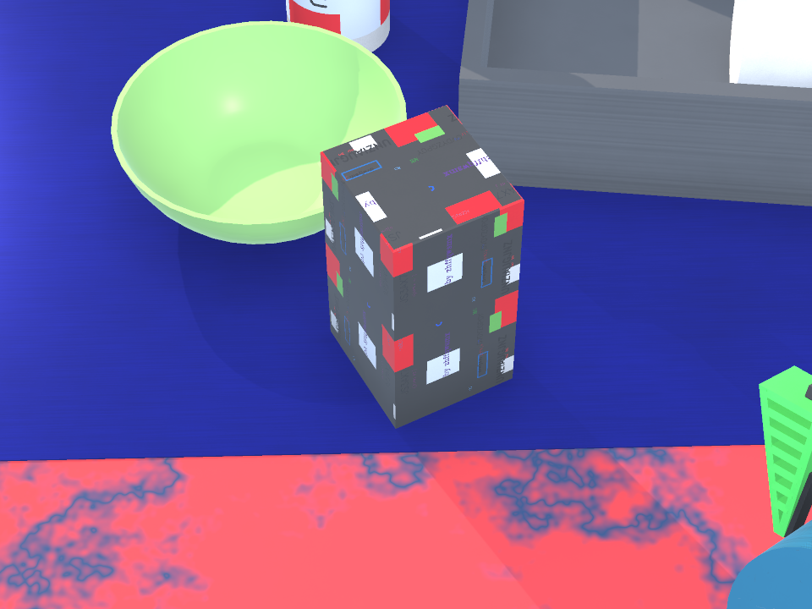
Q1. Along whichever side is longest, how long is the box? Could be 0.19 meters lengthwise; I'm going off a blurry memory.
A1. Estimated 0.145 meters.

